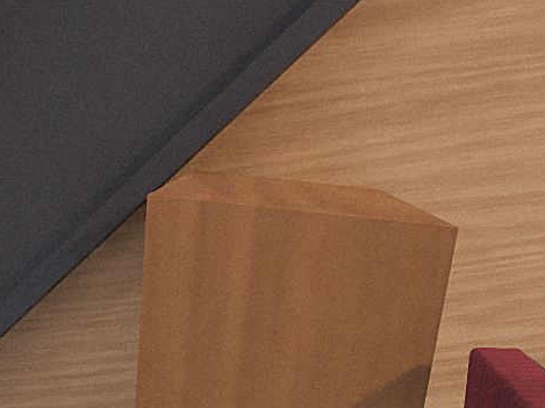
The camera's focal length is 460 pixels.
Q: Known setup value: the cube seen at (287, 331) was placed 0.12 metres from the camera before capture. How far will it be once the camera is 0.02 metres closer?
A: 0.1 metres
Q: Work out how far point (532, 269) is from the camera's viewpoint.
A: 0.201 metres
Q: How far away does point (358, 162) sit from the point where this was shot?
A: 0.192 metres
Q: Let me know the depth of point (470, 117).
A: 0.19 metres
